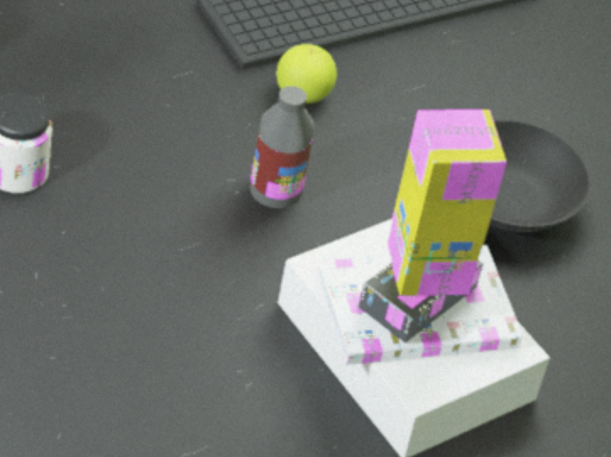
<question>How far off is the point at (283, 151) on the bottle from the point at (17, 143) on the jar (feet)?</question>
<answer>~1 foot</answer>
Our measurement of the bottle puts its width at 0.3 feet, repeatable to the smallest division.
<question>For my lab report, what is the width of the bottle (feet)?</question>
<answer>0.3 feet</answer>
